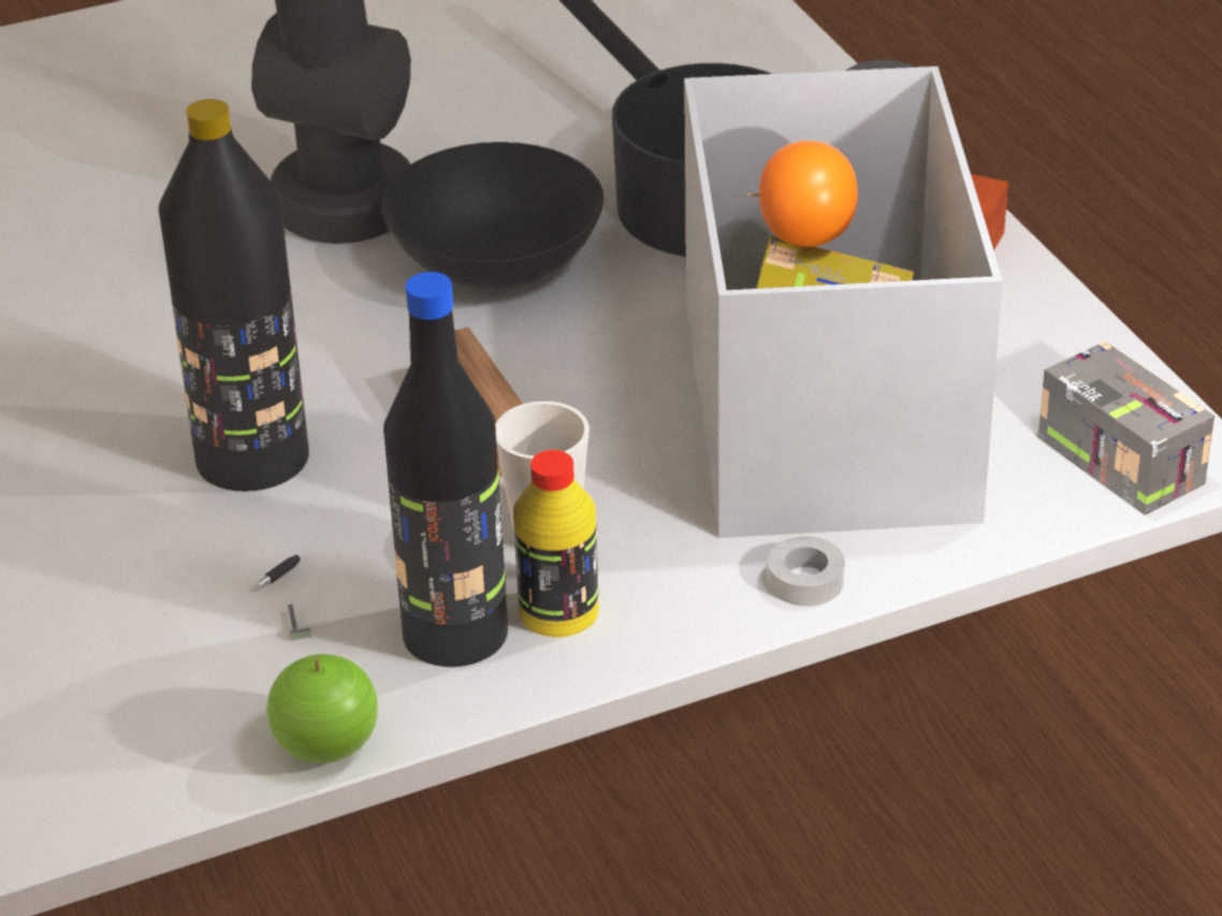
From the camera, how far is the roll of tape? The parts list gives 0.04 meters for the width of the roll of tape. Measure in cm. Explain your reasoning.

True size ≈ 4.0 cm (from the question)
Edges: (767, 571), (844, 571)
Size in pixels = 844 − 767 = 77 px
Focal length ≈ 2780 px
Distance from the camera = focal length × true size ÷ size in pixels = 2780 × 4.0 ÷ 77 = 144.4 cm
